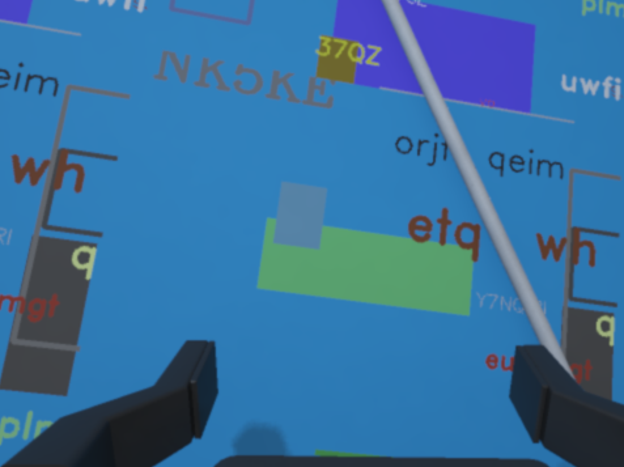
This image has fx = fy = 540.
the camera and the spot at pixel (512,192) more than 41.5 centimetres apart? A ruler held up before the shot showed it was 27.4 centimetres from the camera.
No.
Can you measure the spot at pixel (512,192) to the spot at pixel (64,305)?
I get 22.1 centimetres.
